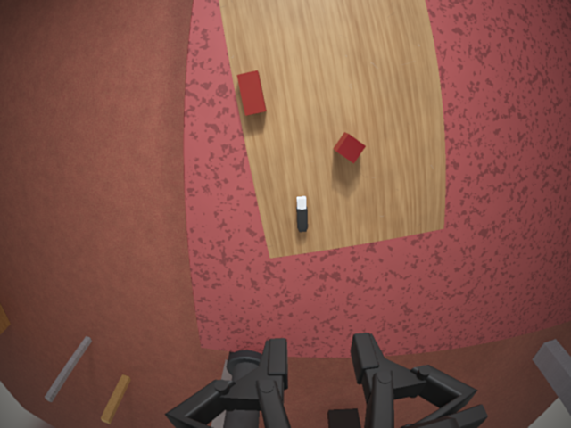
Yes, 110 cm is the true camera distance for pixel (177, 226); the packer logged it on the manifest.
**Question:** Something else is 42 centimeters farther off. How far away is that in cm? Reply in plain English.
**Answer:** It works out to 152 centimeters.

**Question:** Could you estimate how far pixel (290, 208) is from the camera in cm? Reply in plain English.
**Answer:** The distance between the lens and pixel (290, 208) is 39.3 centimeters.

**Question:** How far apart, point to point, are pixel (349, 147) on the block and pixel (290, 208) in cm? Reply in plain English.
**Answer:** Measured in 3D, the distance from pixel (349, 147) on the block to pixel (290, 208) is 12 centimeters.

